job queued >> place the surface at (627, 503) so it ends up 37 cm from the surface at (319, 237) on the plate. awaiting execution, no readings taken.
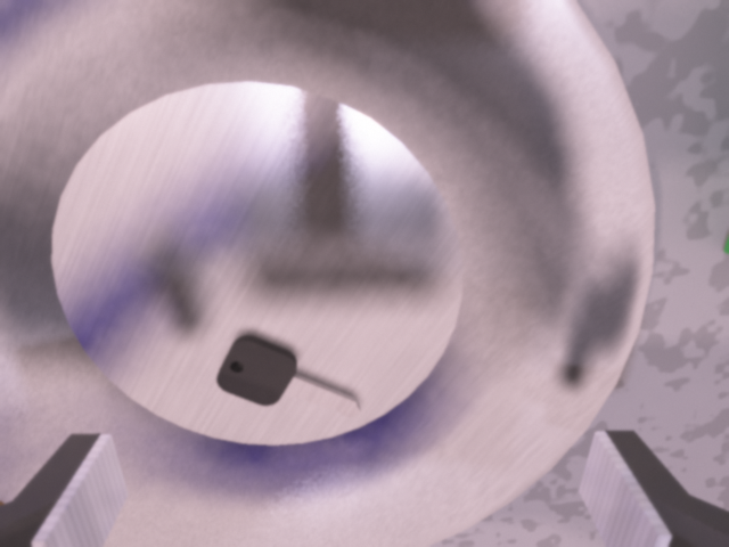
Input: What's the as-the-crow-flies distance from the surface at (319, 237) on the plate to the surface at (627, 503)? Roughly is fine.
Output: 9 cm.
